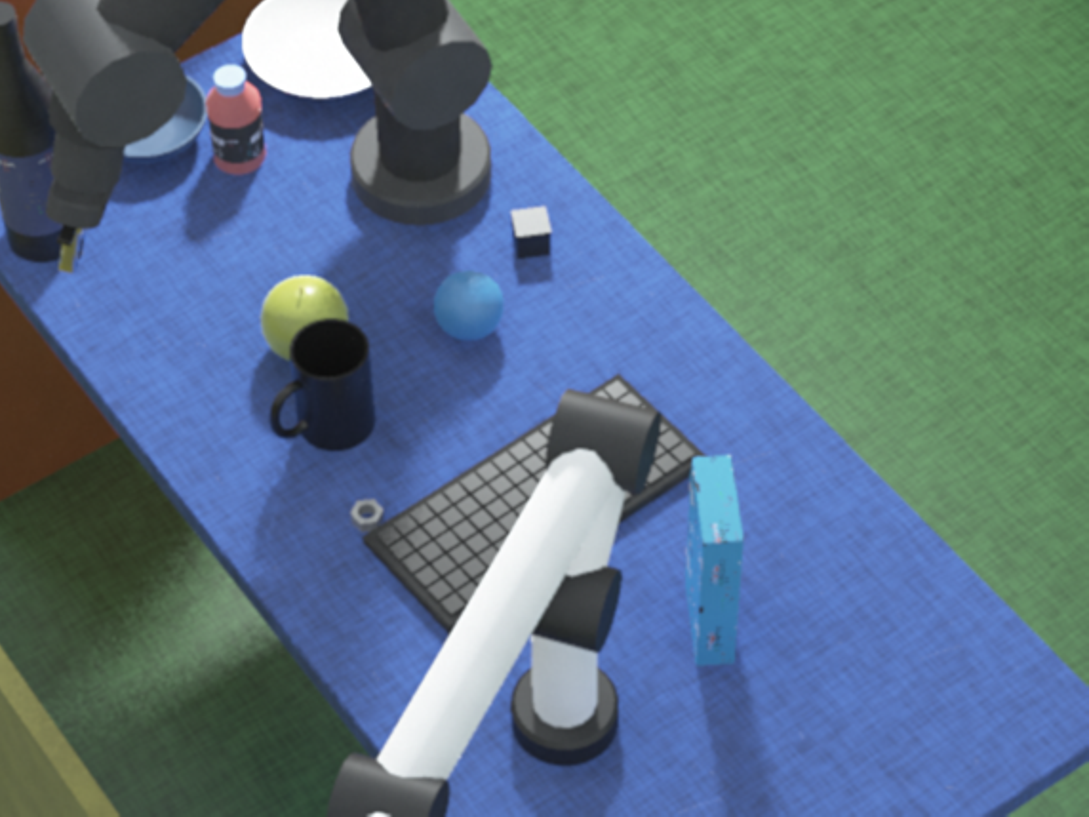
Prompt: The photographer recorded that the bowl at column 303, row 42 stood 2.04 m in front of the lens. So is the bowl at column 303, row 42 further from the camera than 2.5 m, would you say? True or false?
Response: False

